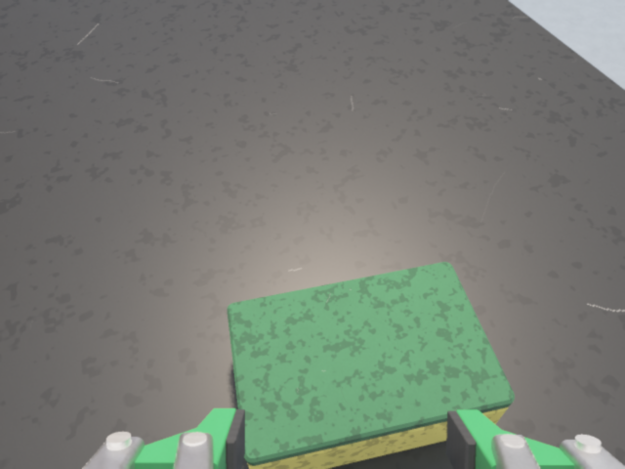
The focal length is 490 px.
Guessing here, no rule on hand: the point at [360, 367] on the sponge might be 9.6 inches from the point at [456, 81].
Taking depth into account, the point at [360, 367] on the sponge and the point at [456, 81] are 9.2 inches apart.
